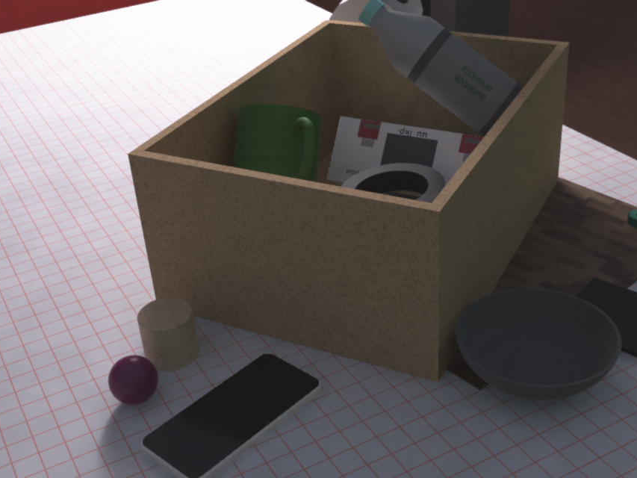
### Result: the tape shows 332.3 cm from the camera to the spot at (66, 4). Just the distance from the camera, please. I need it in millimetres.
Using the given value, 3323 mm.

